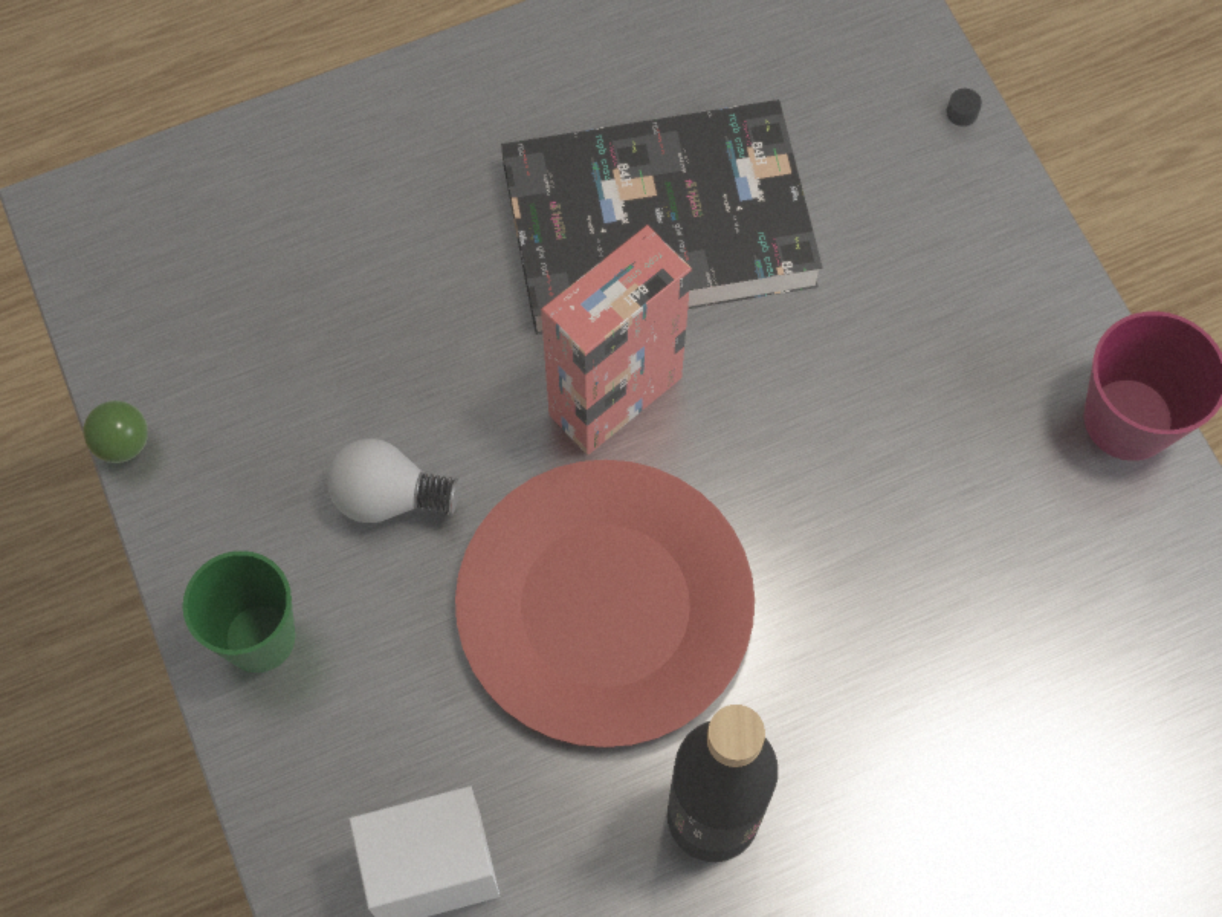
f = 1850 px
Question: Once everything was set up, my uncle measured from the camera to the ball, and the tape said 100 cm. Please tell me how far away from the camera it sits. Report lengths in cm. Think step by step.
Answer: Depth = 100.0 cm (given)
So the depth is 100.0 cm.
